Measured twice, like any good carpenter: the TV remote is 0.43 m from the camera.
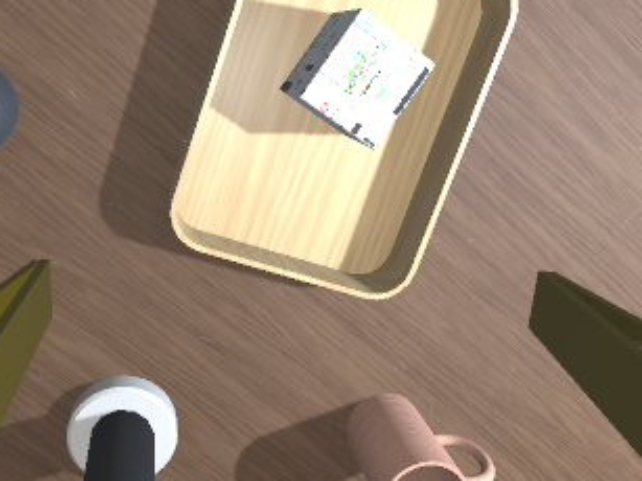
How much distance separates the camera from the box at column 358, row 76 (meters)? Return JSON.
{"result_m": 0.415}
